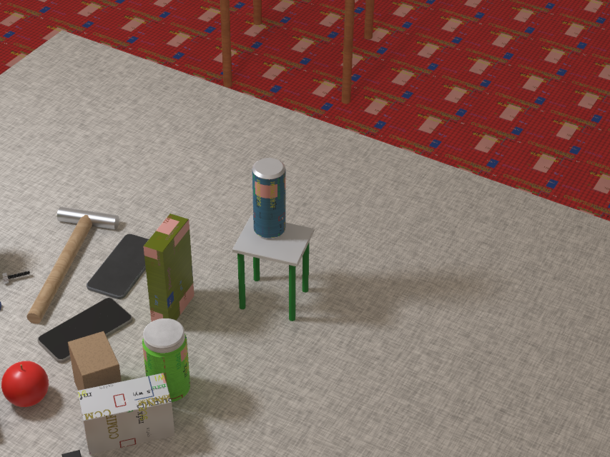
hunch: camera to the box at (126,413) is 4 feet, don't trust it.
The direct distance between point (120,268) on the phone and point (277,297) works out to 1 foot.
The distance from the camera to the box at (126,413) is 6 feet.
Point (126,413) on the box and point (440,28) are 8 feet apart.
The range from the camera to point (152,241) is 6 feet.
